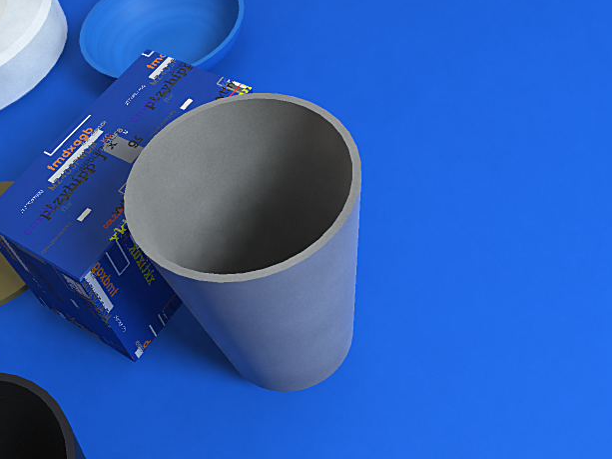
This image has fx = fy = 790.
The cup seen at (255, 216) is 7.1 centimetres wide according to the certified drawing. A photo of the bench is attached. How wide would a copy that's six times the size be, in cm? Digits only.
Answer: 42.6
